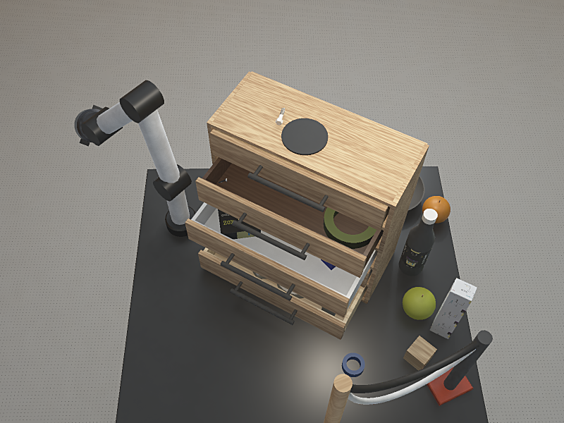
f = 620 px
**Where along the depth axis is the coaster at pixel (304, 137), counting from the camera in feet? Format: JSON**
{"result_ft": 3.9}

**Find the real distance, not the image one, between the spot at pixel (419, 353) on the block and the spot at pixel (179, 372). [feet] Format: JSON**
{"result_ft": 1.7}

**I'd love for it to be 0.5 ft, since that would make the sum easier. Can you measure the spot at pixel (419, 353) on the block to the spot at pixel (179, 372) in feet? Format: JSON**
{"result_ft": 1.7}

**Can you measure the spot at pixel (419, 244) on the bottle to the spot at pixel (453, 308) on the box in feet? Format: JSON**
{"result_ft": 0.5}

